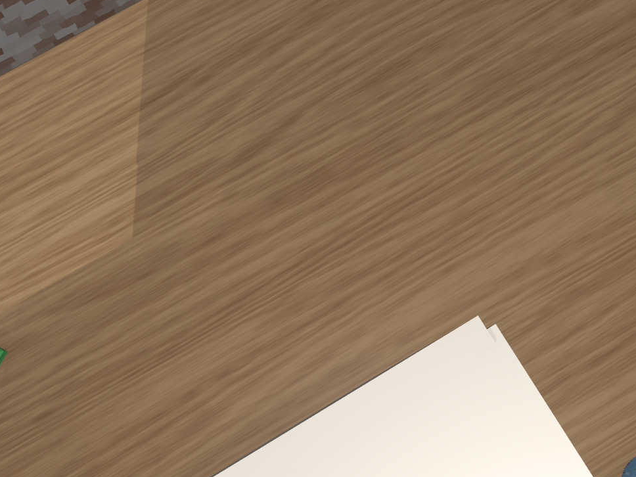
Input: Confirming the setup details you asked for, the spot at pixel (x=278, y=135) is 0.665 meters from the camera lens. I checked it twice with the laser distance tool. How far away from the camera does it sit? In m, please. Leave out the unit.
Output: 0.665
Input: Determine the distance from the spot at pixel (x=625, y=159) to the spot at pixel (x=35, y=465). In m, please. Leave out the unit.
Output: 0.499
